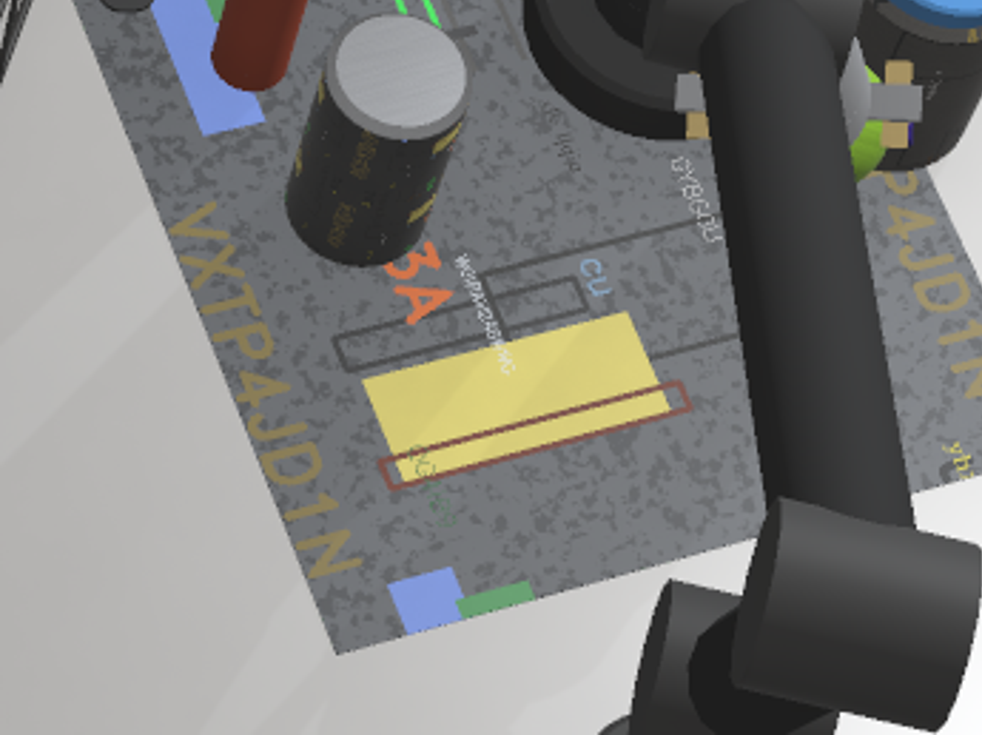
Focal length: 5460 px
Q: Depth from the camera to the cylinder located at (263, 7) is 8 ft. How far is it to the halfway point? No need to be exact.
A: 4 ft.
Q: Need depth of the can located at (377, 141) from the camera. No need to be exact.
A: Approximately 8 ft.
